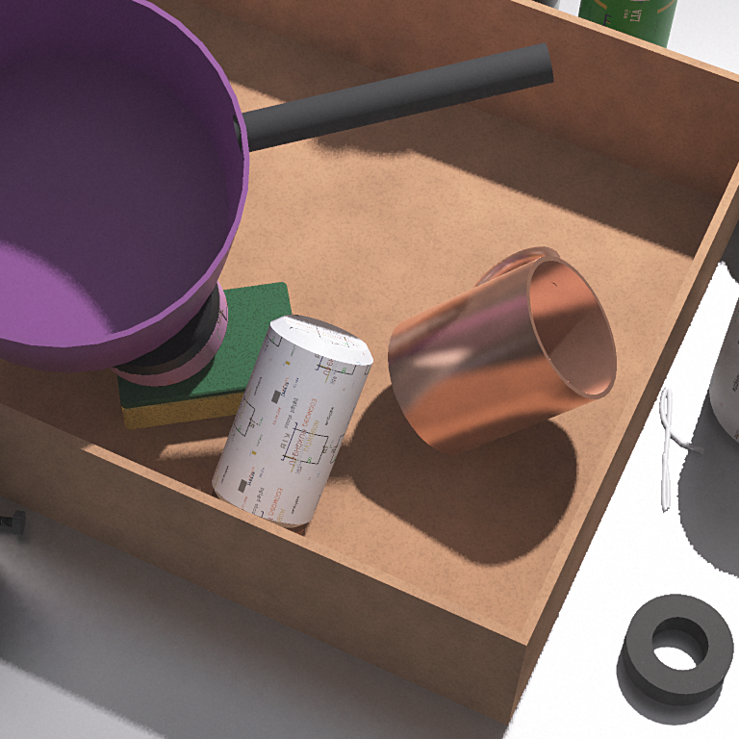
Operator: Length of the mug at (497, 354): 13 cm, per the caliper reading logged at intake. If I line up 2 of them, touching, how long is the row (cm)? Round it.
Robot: 26 cm
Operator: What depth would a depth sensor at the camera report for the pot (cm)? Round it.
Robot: approximately 108 cm
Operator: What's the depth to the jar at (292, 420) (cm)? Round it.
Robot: approximately 102 cm
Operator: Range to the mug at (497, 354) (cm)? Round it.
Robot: approximately 103 cm
